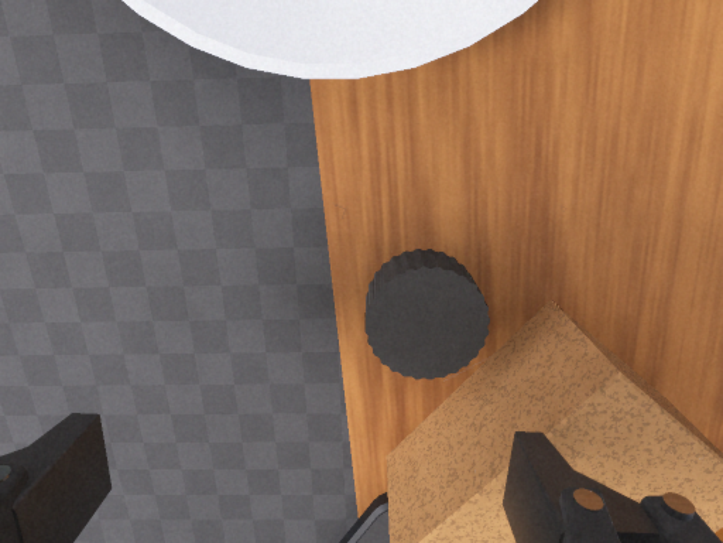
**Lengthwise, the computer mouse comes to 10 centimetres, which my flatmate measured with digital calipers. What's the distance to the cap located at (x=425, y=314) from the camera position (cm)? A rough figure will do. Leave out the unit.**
13

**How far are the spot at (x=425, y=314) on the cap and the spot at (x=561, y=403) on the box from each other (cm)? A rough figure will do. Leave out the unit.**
4

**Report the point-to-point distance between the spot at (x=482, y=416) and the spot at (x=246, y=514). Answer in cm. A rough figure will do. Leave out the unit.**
11

